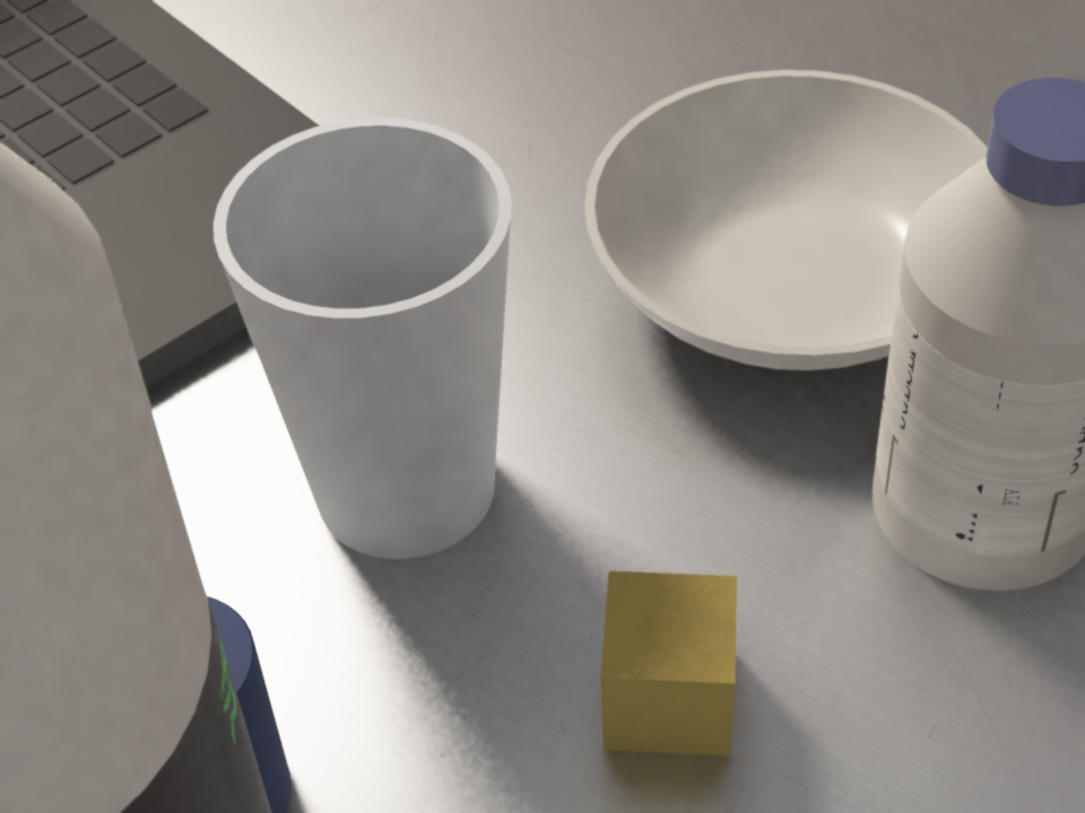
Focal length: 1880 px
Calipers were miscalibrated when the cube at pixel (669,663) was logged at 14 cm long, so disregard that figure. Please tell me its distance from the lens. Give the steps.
Real size ≈ 4.5 cm
Edges: (664, 753), (672, 573)
Size in pixels = sqrt((672 - 664)^2 + (753 - 573)^2) = 180 px
Depth = focal length * real size / size in pixels = 1880 * 4.5 / 180 = 47.0 cm
